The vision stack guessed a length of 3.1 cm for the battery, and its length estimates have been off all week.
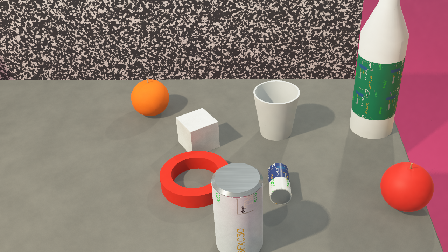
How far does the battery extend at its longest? I'd put the battery at 6.7 cm.
